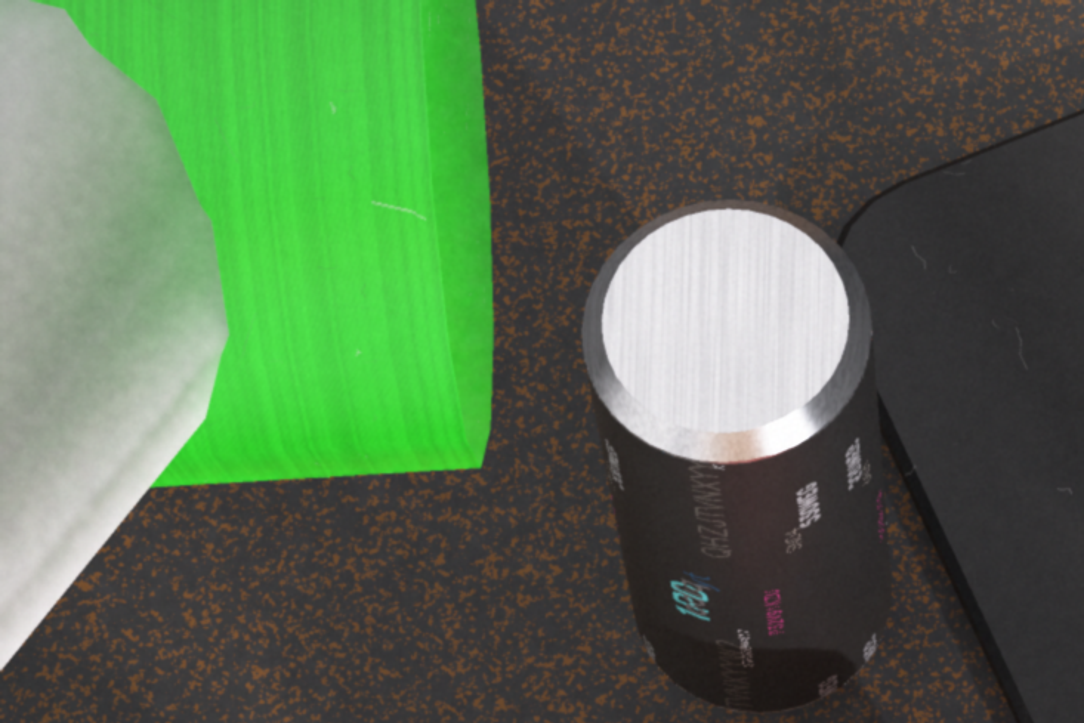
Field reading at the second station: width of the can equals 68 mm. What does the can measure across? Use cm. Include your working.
True size ≈ 6.8 cm (as stated)
Answer: 6.8 cm
